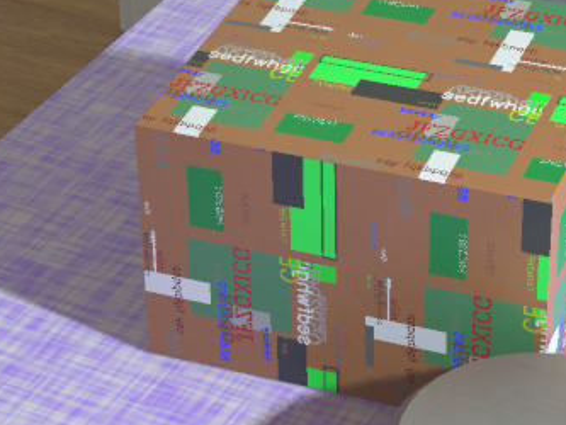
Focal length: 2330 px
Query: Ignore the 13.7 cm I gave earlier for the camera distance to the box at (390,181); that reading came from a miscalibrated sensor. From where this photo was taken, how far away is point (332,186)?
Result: 63.9 cm
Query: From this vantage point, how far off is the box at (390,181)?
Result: 63.1 cm
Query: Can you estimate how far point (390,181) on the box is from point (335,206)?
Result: 2 cm
